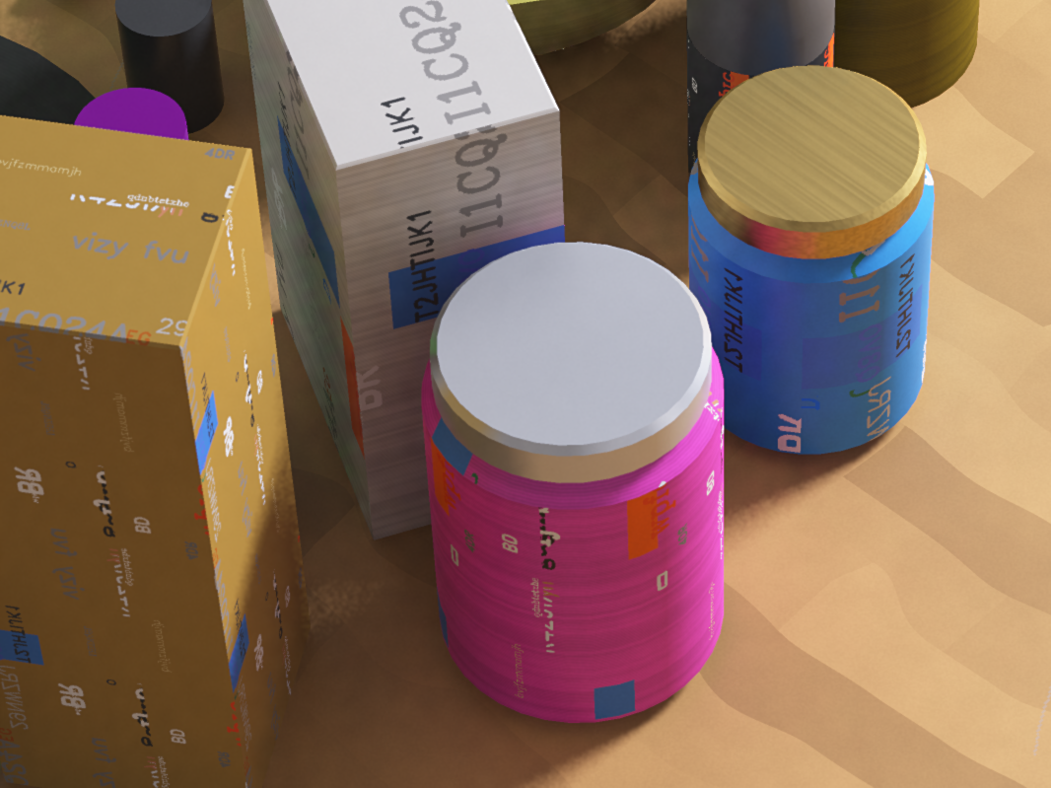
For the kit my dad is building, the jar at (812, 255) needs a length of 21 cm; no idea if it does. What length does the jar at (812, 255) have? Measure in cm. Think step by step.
Distance from the camera ≈ 121.9 cm
Opposite edges: (810, 66), (810, 453)
Span in the image = 453 − 66 = 387 px
Focal length ≈ 4250 px
Actual span = distance from the camera × span in the image ÷ focal length = 121.9 × 387 ÷ 4250 = 11.1 cm
